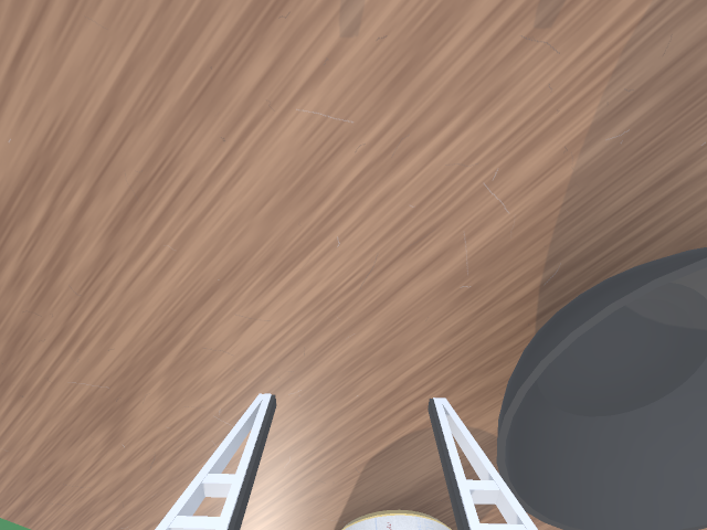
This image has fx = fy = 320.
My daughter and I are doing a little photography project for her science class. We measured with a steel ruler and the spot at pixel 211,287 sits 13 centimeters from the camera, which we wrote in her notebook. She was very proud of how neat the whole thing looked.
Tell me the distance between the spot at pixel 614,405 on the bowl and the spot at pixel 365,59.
~19 centimeters.
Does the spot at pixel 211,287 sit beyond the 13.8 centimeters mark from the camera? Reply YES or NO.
NO.
